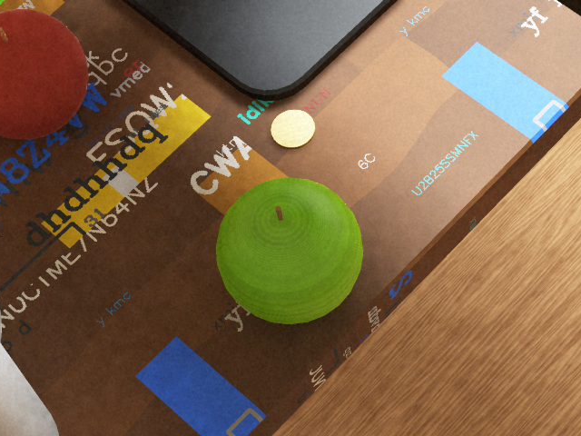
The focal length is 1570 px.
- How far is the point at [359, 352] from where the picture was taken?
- About 1806 millimeters
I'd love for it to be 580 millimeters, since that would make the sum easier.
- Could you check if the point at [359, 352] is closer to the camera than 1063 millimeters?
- No
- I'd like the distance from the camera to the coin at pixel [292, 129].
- About 859 millimeters
